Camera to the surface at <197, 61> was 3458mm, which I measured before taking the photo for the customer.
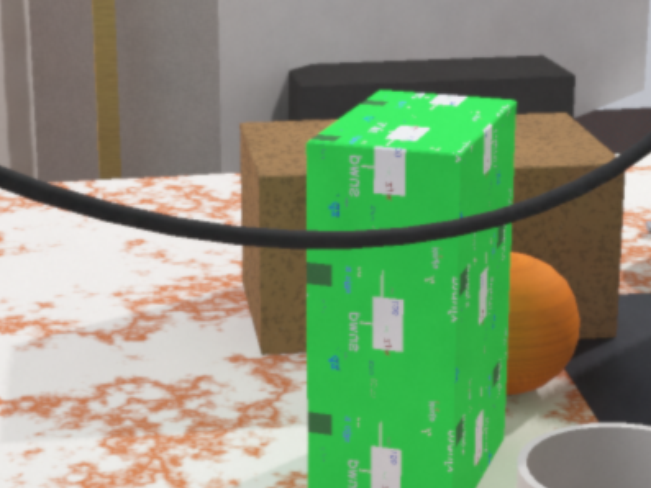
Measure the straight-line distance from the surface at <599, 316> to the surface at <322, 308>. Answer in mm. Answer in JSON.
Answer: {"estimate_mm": 264}
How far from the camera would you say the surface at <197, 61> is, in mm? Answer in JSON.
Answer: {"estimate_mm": 3458}
